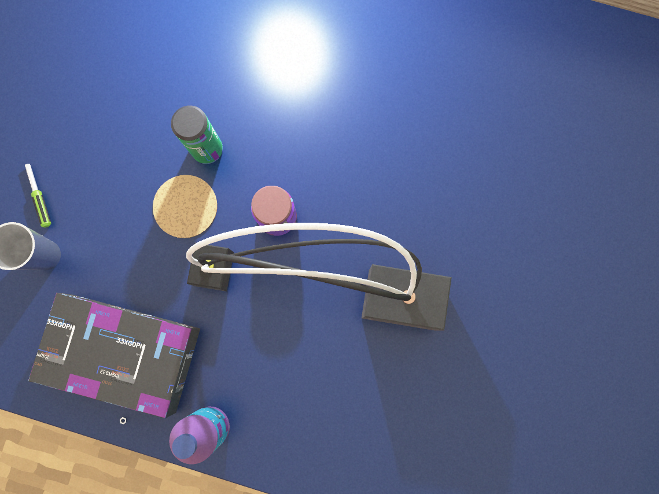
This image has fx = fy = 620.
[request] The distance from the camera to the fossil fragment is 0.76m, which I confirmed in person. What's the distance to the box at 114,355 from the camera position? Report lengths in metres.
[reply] Somewhere near 0.92m.
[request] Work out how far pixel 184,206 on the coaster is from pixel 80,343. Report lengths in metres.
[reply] Estimated: 0.26m.
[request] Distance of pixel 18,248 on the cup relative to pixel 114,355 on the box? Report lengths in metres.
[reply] It comes to 0.23m.
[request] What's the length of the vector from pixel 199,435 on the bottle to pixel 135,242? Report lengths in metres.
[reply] Looks like 0.35m.
